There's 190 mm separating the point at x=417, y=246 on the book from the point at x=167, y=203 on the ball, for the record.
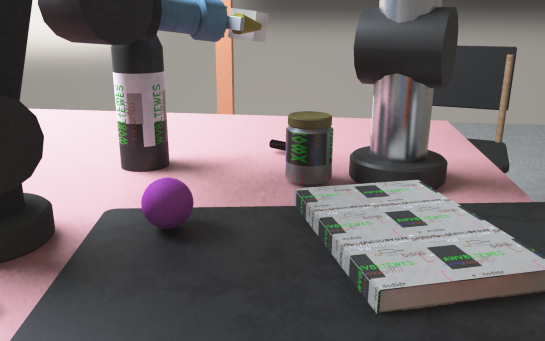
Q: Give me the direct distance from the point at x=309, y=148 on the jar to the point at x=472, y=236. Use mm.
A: 192 mm
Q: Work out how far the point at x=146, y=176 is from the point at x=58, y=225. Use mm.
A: 144 mm
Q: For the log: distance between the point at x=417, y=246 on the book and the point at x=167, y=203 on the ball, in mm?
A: 190 mm
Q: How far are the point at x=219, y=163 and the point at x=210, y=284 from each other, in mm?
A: 289 mm
